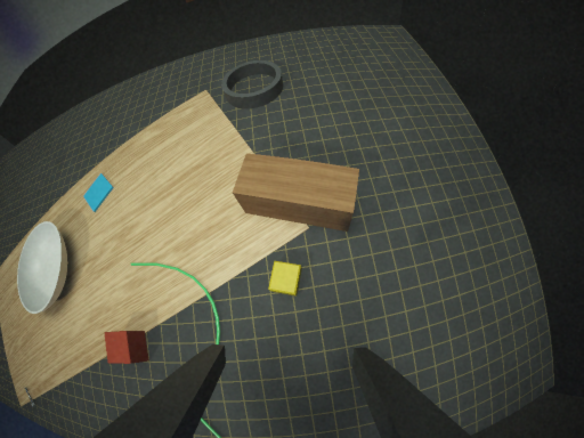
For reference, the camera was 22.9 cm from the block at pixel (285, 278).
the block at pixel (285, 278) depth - 22.9 cm
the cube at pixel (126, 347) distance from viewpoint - 20.1 cm
